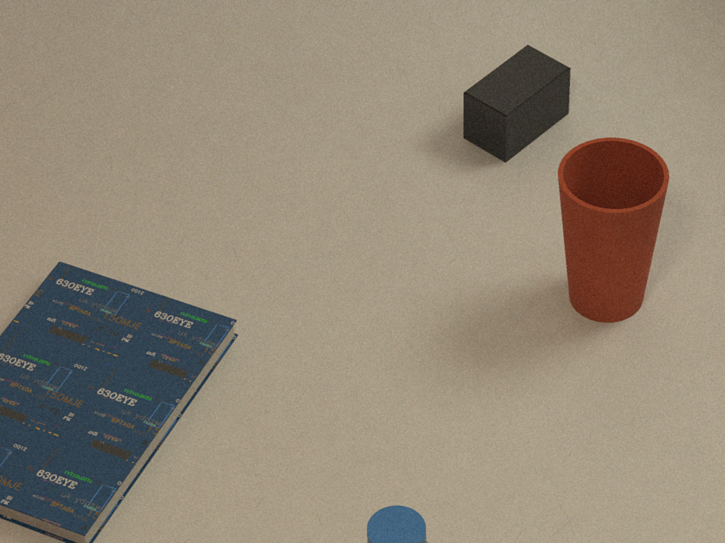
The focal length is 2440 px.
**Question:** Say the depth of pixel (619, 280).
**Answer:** The distance from the camera to pixel (619, 280) is 1.45 m.

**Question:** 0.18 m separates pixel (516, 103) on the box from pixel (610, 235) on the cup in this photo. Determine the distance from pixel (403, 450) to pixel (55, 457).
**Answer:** Measured in 3D, the distance from pixel (403, 450) to pixel (55, 457) is 0.2 m.

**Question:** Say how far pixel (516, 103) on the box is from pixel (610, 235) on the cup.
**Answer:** Pixel (516, 103) on the box and pixel (610, 235) on the cup are 0.18 m apart.

